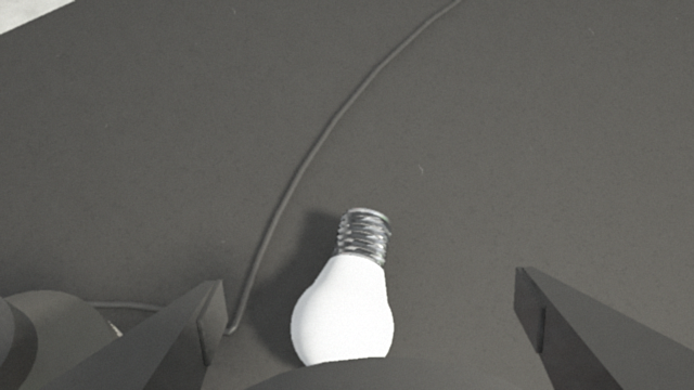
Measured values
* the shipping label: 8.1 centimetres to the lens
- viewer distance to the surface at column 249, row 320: 25.3 centimetres
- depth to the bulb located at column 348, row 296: 21.5 centimetres
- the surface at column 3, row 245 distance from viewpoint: 26.7 centimetres
